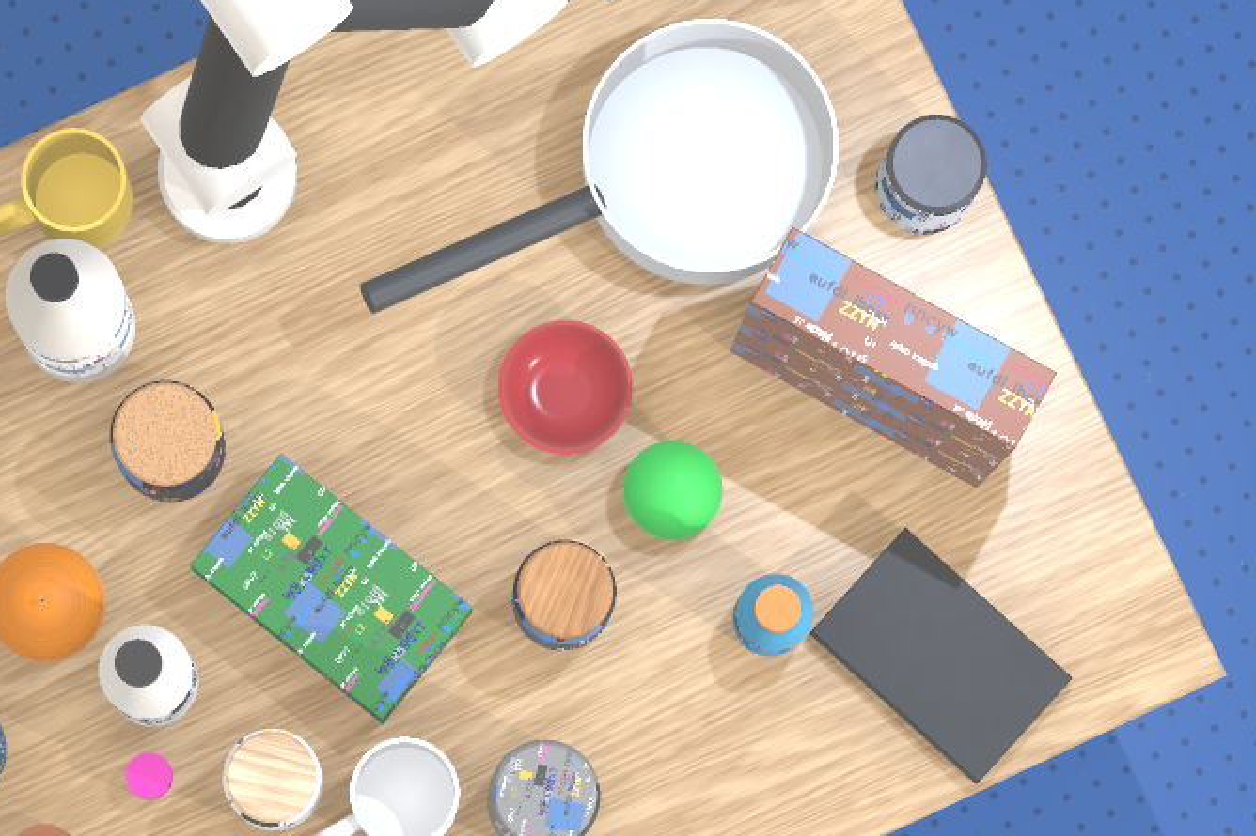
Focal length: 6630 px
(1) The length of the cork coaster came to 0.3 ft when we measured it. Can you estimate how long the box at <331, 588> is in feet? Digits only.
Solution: 0.5
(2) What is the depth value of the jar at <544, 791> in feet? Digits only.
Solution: 14.1
